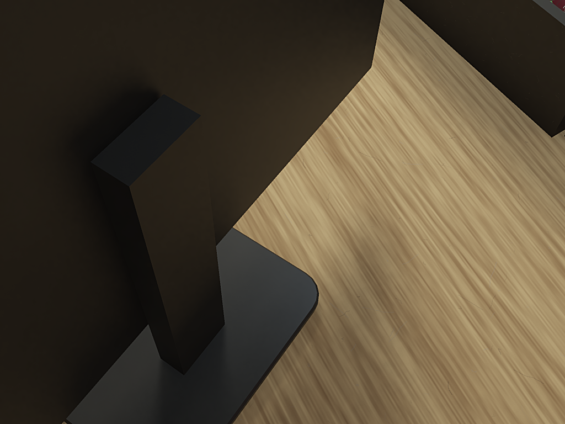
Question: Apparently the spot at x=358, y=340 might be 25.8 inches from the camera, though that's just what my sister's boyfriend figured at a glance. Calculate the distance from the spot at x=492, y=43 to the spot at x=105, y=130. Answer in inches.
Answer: Looks like 20.4 inches.

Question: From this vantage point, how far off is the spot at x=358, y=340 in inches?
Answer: It's 22.7 inches away.

